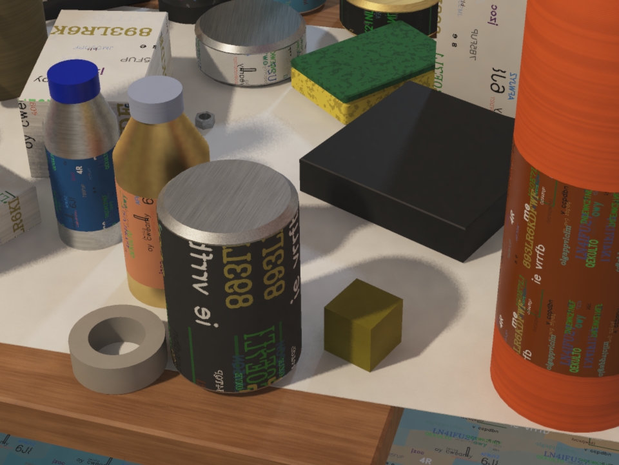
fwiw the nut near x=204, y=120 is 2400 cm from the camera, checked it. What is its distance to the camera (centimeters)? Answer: Roughly 92 cm. The 2400 cm figure must have the wrong number or unit.
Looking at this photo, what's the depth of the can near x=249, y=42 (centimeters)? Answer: about 95 cm
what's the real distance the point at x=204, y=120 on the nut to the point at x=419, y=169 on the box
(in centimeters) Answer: about 17 cm
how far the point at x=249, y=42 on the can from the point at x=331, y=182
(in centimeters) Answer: about 17 cm
